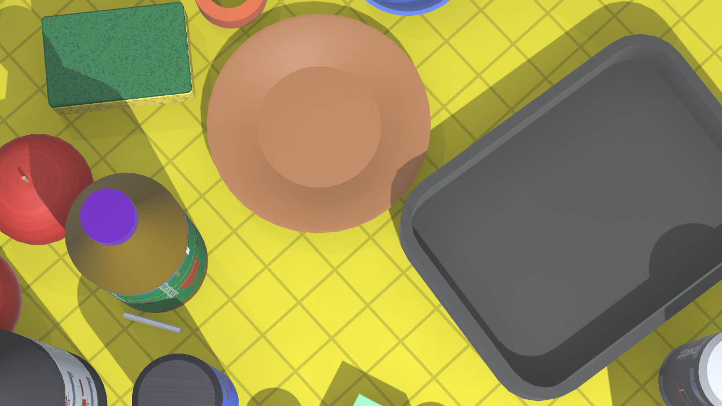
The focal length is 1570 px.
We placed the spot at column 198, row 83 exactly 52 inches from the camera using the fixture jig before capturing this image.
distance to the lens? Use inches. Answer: 52 inches
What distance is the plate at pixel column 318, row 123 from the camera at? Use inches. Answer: 51.6 inches
